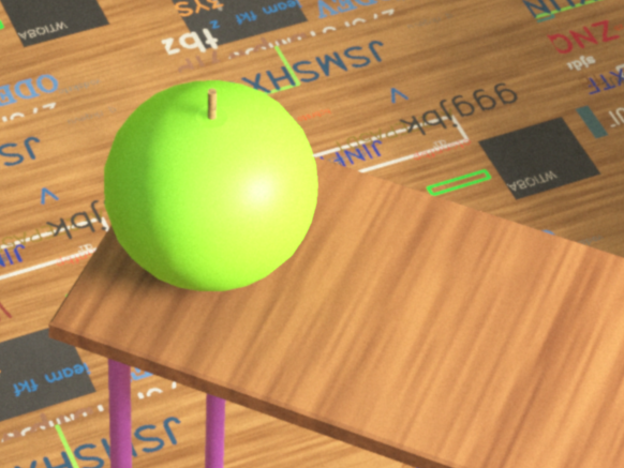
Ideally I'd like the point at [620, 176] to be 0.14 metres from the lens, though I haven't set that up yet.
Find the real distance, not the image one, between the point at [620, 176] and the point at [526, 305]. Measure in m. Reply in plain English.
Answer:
Looks like 0.411m.
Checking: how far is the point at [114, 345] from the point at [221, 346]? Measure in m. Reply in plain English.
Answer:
Estimated: 0.031m.
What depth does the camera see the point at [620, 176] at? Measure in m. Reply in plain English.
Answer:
The depth is 1.17m.
